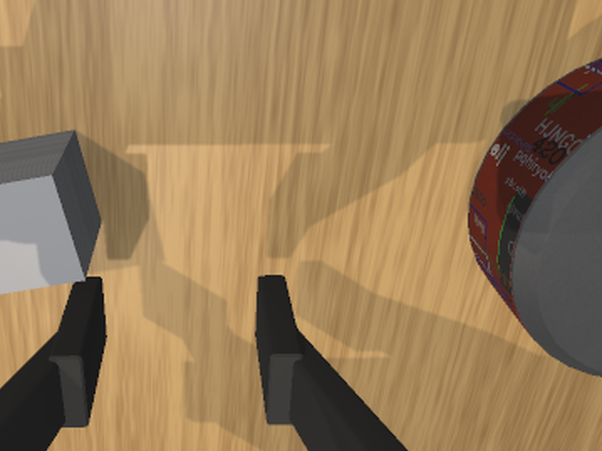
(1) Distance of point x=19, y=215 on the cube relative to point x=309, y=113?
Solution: 0.079 metres
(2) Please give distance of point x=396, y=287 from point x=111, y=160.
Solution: 0.095 metres
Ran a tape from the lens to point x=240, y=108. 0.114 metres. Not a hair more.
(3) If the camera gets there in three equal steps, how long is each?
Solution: 0.038 metres
